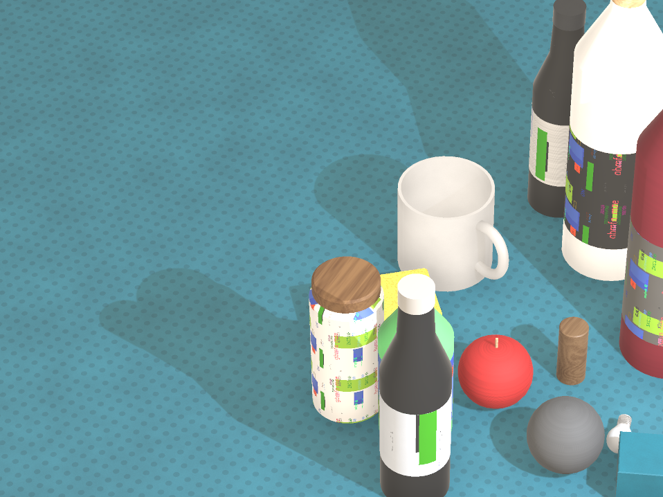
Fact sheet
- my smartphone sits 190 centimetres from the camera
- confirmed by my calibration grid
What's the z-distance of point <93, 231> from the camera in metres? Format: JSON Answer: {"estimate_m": 2.26}
